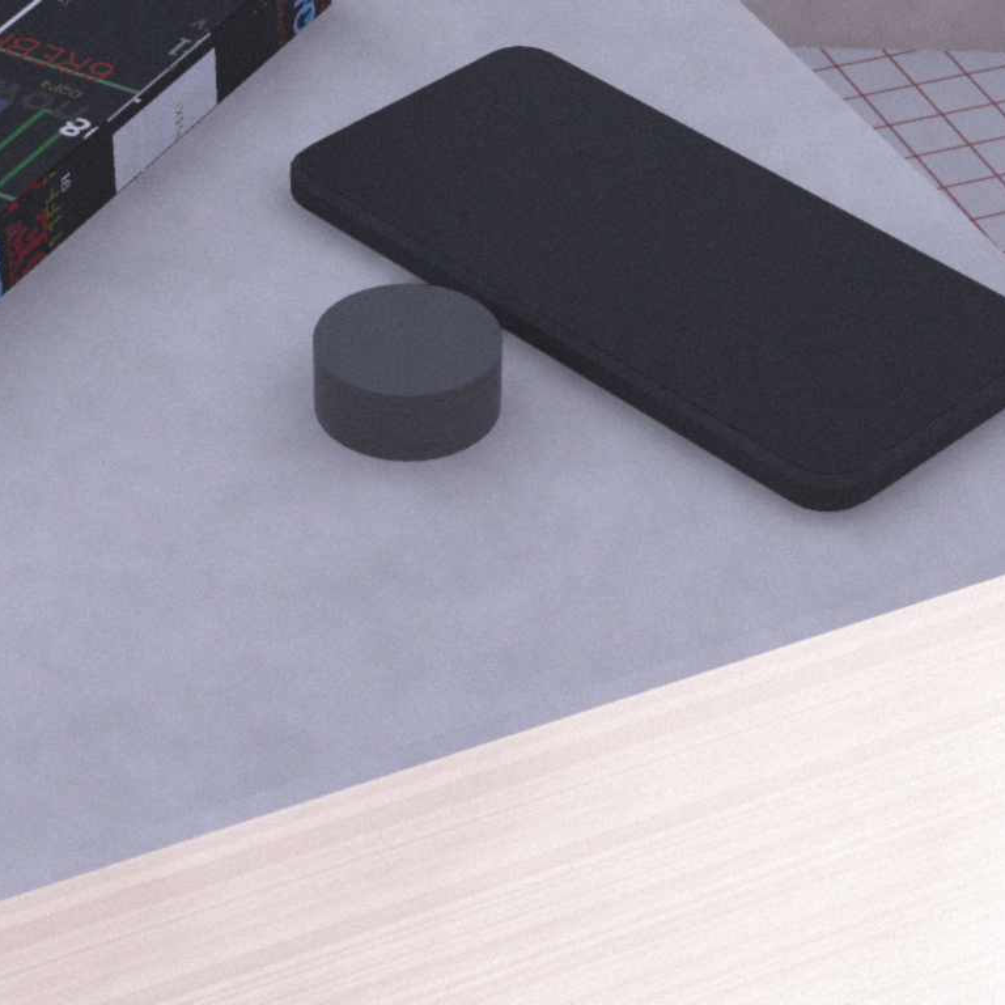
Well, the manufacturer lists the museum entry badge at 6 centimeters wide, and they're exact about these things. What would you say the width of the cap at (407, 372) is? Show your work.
Distance: about 63.2 cm
Edge pixels: (313, 372), (501, 372)
Apparent size = 501 - 313 = 188 px
Focal length: about 3480 px
True size = distance * apparent size / focal length = 63.2 * 188 / 3480 = 3.4 cm
